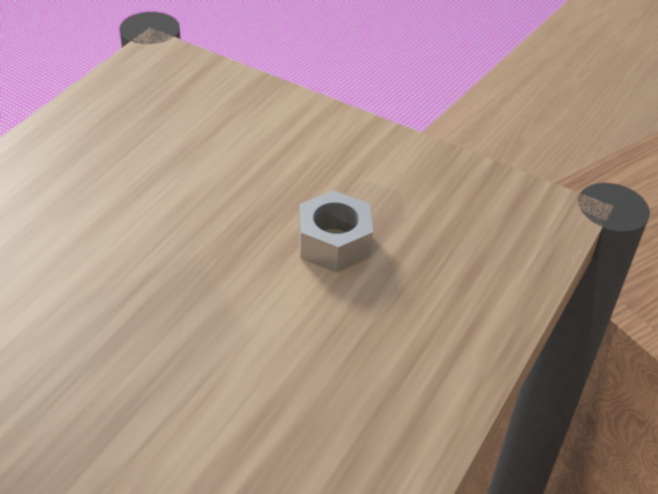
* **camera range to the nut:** 27 centimetres
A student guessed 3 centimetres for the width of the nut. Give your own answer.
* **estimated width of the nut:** 2 centimetres
